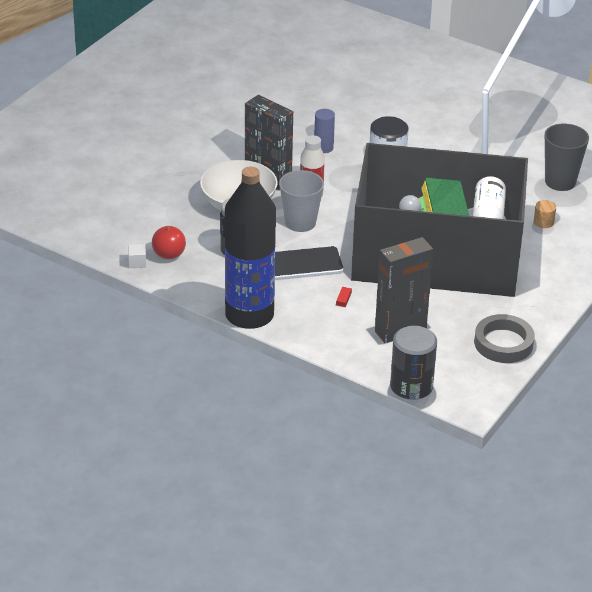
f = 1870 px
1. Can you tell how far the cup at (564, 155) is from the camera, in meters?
I'd say 3.6 metres.
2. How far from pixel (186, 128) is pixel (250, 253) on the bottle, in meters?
Approximately 0.7 metres.
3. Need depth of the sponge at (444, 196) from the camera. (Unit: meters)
3.4 metres from the camera.
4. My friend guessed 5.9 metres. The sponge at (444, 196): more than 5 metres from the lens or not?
No.
